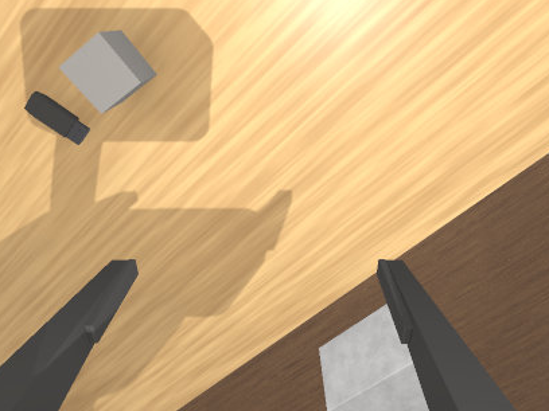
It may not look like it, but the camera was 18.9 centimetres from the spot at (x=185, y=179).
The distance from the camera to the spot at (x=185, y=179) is 18.9 centimetres.
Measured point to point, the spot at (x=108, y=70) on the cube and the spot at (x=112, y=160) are 5.4 centimetres apart.
